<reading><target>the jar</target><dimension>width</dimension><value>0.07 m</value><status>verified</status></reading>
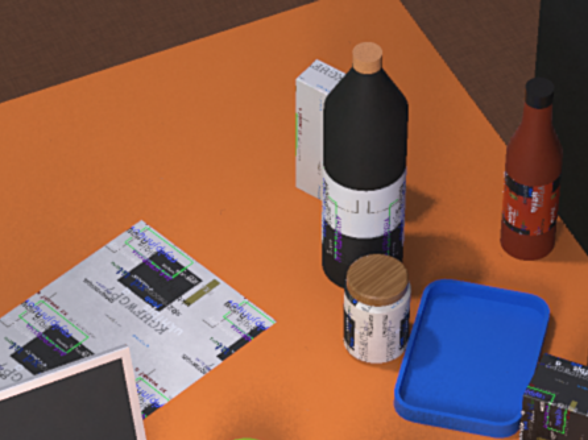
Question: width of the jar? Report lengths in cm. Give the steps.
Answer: True size = 7.0 cm (given)
There's nothing to calculate: the width is 7.0 cm.
